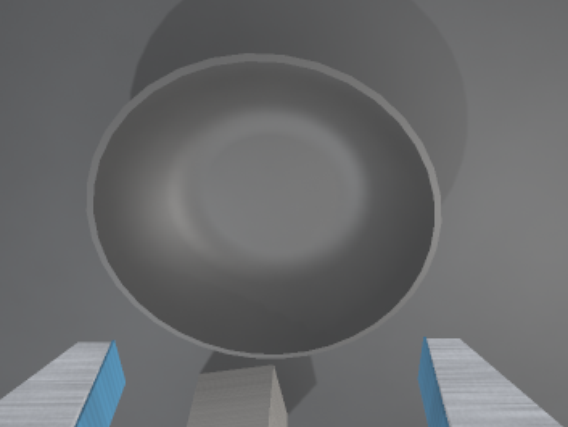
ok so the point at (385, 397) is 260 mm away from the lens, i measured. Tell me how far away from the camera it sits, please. 260 mm
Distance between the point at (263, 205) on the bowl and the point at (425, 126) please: 68 mm
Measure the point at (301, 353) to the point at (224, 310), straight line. 35 mm
